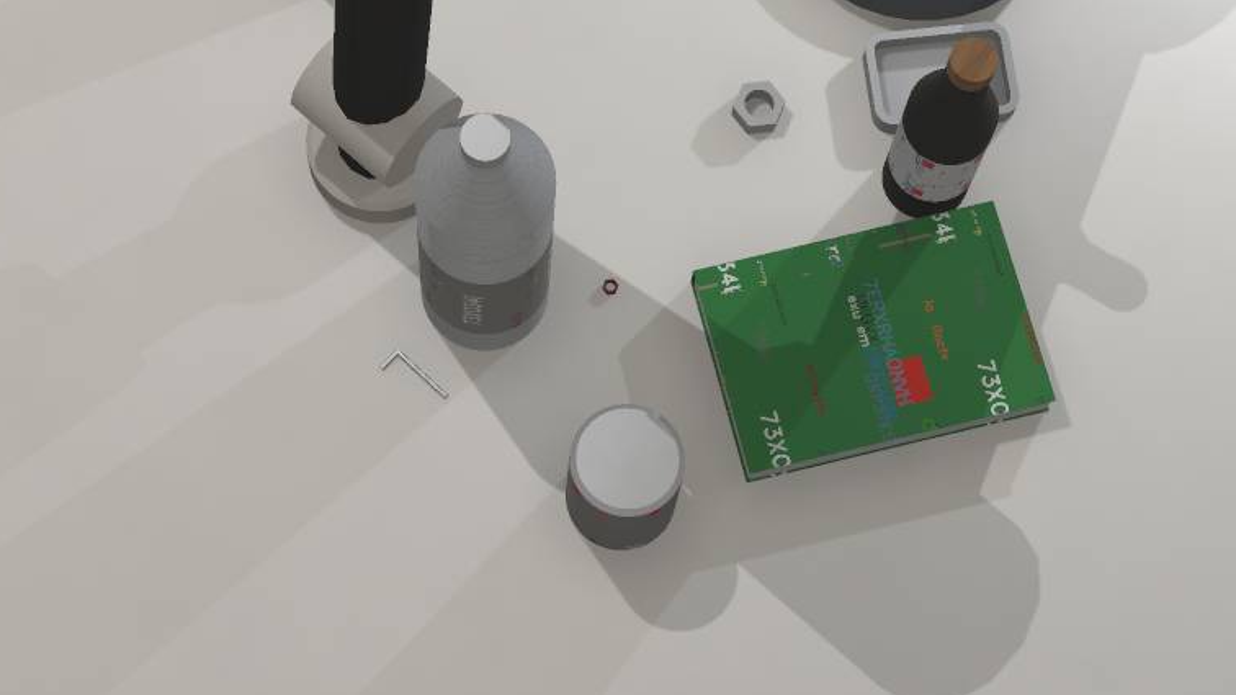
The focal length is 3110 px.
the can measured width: 0.07 meters
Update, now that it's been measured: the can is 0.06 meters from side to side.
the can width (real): 0.06 meters
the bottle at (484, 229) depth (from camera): 1.61 meters
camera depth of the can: 1.69 meters
